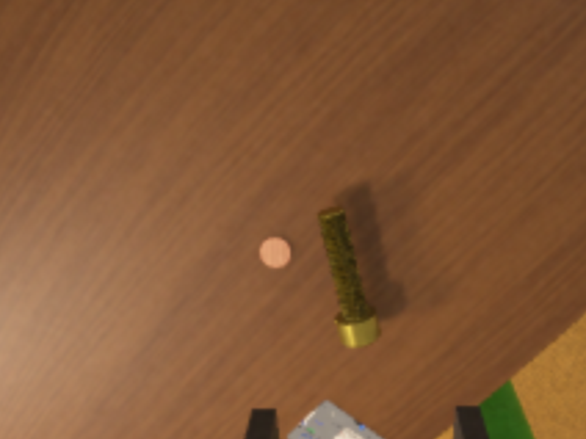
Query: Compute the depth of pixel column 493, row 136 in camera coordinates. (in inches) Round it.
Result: The distance from the camera to pixel column 493, row 136 is 15 in.
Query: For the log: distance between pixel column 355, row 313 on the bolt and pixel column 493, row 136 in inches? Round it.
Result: Between pixel column 355, row 313 on the bolt and pixel column 493, row 136, the distance is 6 in.
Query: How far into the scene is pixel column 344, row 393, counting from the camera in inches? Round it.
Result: The z-distance from the camera to pixel column 344, row 393 is 18 in.
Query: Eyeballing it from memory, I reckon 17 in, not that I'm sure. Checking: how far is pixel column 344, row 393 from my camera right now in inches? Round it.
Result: Measured from the camera, pixel column 344, row 393 is 18 in away.
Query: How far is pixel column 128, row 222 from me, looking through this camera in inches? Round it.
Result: Along the camera's viewing axis, pixel column 128, row 222 is 17 in out.
